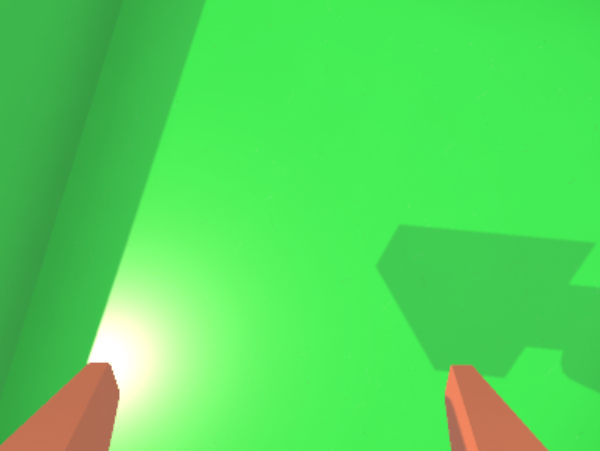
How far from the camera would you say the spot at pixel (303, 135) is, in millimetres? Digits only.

228

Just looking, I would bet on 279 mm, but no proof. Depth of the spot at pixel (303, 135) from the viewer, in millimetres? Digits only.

228

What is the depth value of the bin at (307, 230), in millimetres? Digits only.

229

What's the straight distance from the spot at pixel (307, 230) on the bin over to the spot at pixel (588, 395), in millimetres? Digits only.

112

